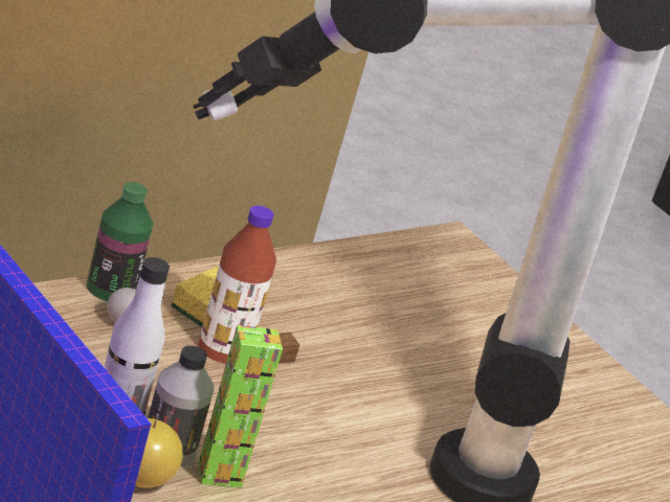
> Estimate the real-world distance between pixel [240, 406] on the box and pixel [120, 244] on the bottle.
1.2 feet.
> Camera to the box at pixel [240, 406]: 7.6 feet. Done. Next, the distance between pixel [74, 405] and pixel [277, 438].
2.9 feet.
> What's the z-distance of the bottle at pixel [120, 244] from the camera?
8.5 feet.
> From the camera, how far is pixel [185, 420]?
7.7 feet.
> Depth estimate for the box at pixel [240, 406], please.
7.6 feet.
